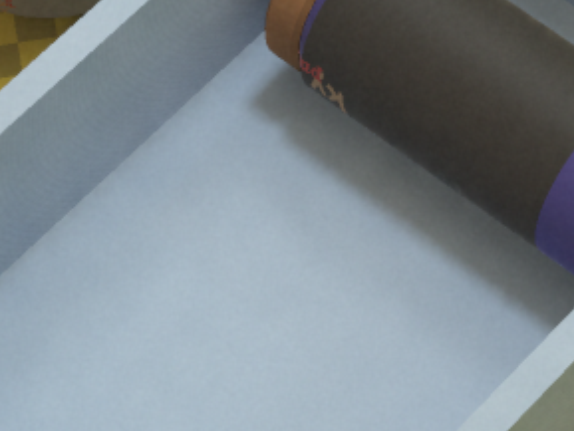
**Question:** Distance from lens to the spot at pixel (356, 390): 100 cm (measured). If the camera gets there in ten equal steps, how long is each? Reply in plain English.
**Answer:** That comes to 10 cm.

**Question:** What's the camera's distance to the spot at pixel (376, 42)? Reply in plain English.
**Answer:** The depth is 100.7 cm.

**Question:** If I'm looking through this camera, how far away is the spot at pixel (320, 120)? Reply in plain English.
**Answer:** The depth is 105.2 cm.

